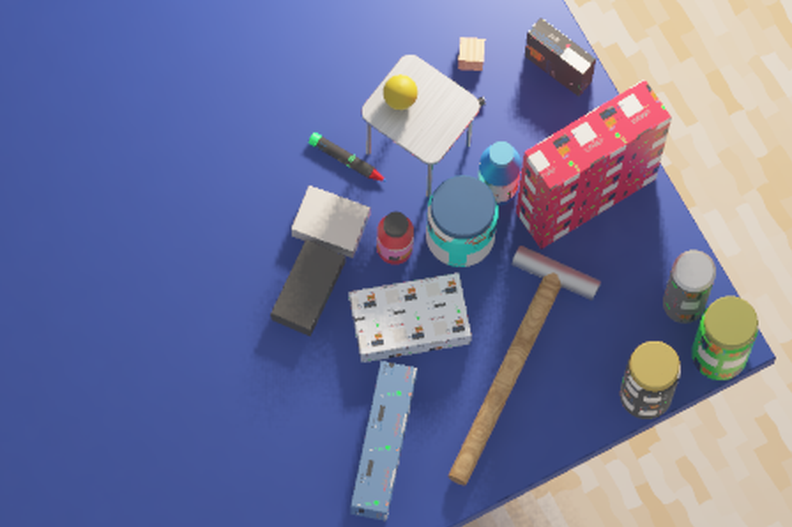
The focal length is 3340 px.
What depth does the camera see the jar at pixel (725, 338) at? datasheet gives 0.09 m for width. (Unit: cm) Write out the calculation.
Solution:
True size = 9.0 cm (from the question)
Endpoints: (698, 328), (751, 346)
Apparent size = √((751 - 698)² + (346 - 328)²) = 56 px
Distance = focal length × true size / apparent size = 3340 × 9.0 / 56 = 536.8 cm
